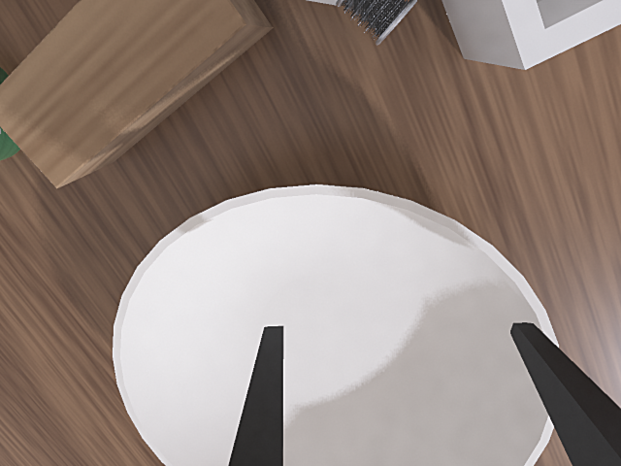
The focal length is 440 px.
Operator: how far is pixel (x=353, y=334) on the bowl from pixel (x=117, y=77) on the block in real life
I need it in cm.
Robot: 13.2 centimeters
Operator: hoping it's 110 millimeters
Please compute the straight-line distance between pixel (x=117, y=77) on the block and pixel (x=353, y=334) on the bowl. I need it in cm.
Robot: 13.2 centimeters
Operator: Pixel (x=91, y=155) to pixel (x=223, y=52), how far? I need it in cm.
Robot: 5.3 centimeters
